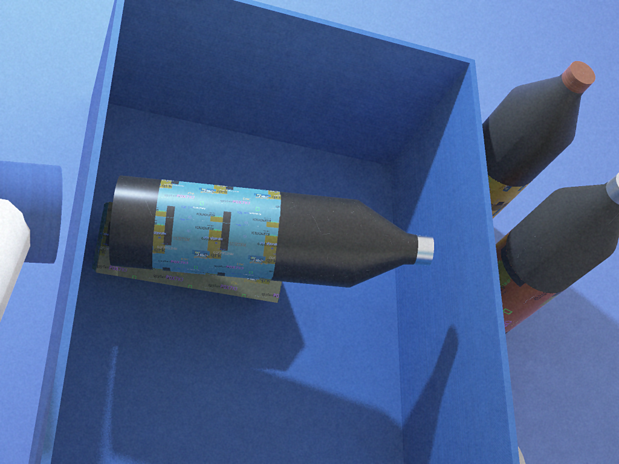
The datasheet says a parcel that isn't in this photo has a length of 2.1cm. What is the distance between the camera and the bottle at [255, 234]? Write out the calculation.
Physical size: about 31.2 cm
Edges: (110, 220), (433, 252)
Size in the image = sqrt((433 - 110)^2 + (252 - 220)^2) = 325 px
Focal length: about 890 px
Distance = focal length * physical size / size in the image = 890 * 31.2 / 325 = 85.4 cm
